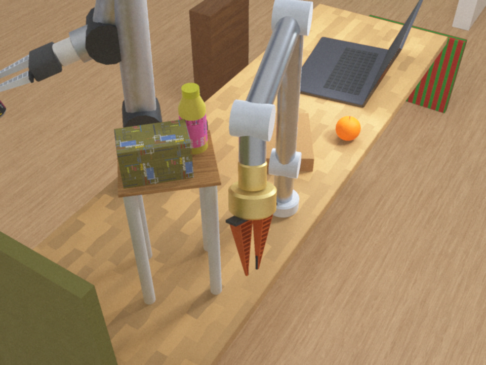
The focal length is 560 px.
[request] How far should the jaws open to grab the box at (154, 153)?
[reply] ~11.9 cm
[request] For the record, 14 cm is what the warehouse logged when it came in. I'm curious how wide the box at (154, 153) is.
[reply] 14 cm
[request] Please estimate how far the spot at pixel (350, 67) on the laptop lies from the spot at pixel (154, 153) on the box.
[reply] ~125.5 cm
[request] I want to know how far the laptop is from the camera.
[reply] ~212.1 cm
